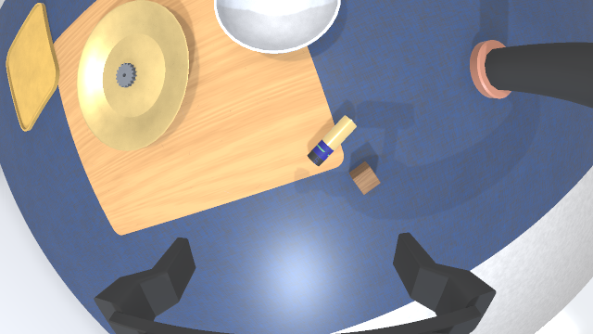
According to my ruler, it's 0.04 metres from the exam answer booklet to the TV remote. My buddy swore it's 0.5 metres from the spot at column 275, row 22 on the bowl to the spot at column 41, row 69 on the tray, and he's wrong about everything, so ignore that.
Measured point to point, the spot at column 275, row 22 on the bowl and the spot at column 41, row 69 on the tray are 0.48 metres apart.
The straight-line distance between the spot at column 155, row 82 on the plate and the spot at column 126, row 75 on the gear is 0.05 metres.
